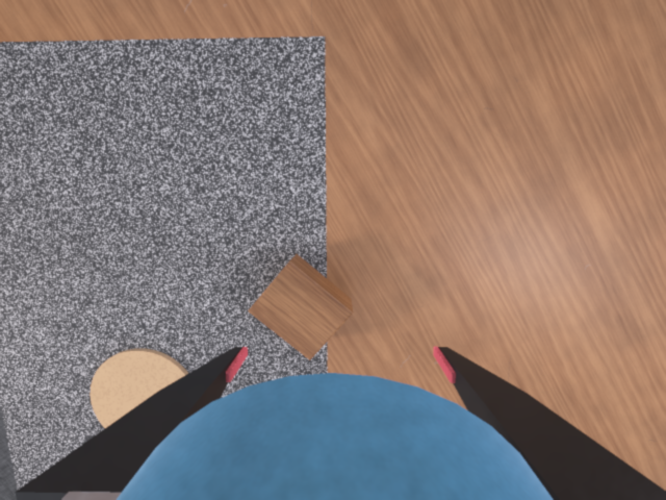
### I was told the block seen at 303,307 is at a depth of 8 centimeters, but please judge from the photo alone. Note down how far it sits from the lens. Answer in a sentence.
Seen from the camera, the block seen at 303,307 lies at a depth of 18 centimeters.

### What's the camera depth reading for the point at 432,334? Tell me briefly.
The depth at the point at 432,334 is 22 centimeters.

